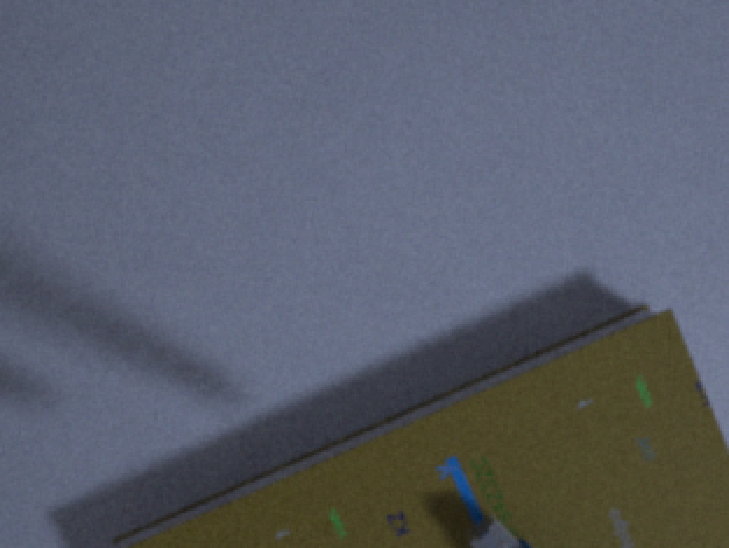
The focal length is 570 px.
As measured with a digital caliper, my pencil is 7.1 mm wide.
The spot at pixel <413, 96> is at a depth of 212 mm.
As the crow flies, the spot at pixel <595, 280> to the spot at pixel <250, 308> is 128 mm.
